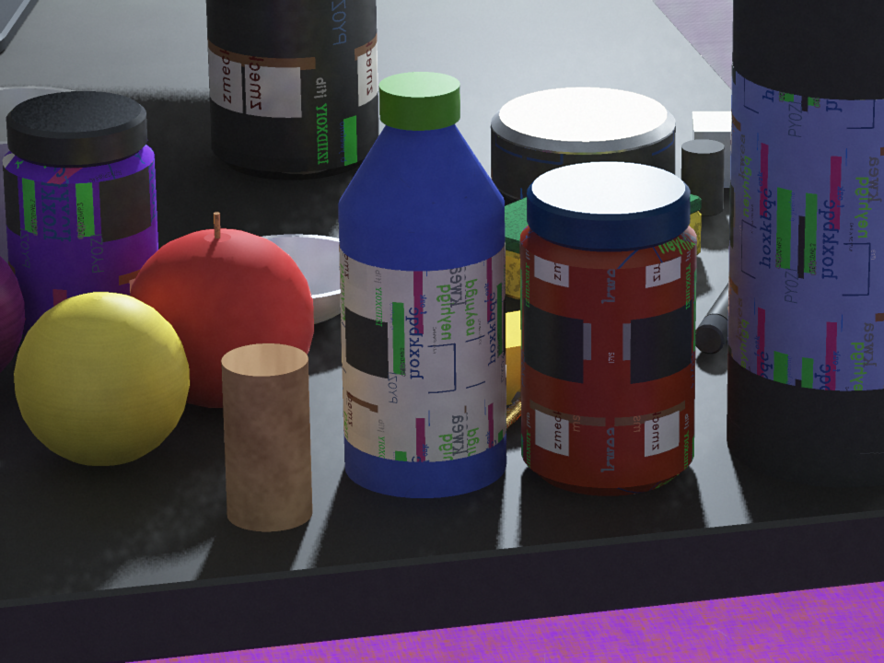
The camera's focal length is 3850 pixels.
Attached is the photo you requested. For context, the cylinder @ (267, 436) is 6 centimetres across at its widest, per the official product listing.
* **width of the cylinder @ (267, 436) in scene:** 6 centimetres.
